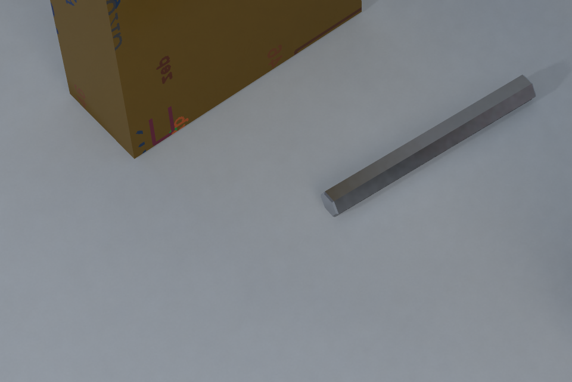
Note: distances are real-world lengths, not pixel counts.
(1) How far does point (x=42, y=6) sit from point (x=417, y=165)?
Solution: 5.8 in
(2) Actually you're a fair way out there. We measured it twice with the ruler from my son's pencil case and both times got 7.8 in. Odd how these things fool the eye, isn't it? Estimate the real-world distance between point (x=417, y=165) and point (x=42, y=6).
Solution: 7.8 in
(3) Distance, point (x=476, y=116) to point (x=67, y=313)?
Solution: 7.6 in
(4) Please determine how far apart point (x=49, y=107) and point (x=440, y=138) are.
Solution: 6.9 in
